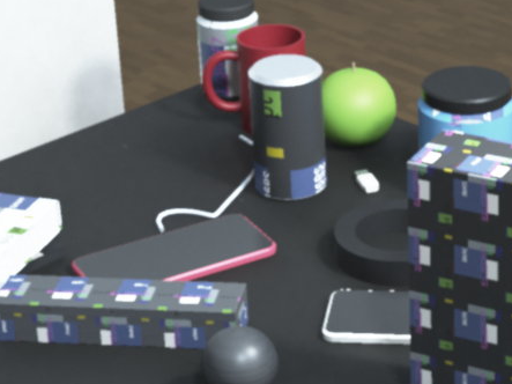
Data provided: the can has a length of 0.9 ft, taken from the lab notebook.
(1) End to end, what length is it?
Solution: Along its longest axis, the can measures 0.9 ft.
